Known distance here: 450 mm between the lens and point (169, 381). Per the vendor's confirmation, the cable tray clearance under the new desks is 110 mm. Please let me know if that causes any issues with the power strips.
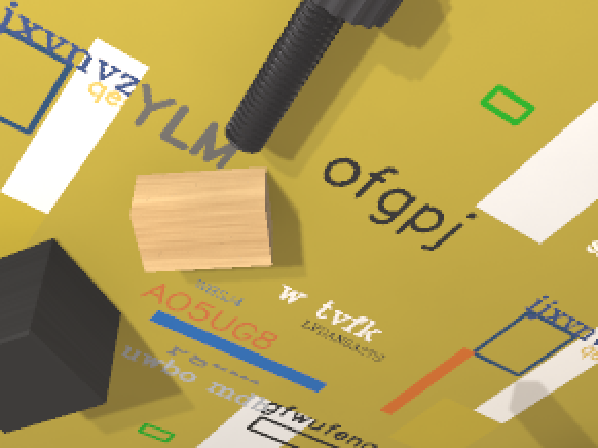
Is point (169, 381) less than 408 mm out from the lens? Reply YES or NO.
NO.
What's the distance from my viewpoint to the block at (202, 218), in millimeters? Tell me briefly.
The depth is 340 mm.
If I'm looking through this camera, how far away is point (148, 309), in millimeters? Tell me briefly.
Depth: 412 mm.
